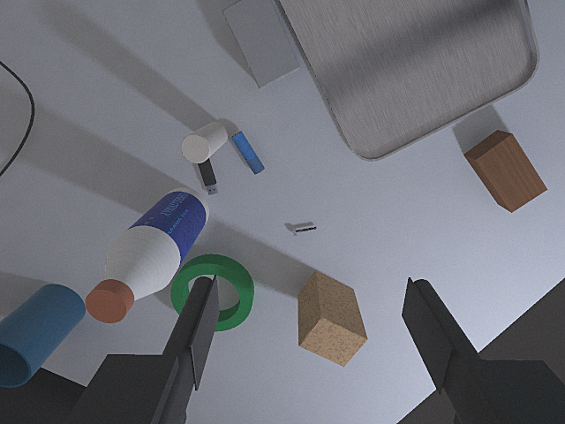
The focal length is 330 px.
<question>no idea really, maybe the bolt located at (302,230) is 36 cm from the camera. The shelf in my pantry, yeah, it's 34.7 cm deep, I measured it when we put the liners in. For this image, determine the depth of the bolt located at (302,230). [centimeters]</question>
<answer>41.3 cm</answer>
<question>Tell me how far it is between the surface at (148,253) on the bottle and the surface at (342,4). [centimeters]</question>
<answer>29.7 cm</answer>
